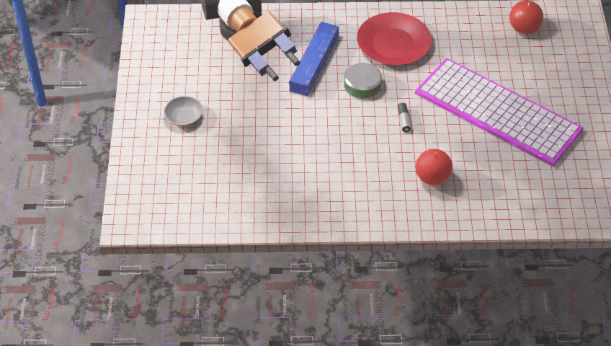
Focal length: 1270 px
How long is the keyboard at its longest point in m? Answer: 0.36 m.
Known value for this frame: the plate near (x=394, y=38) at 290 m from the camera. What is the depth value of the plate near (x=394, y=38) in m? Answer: 290 m can't be right. It looks like about 2.97 m.
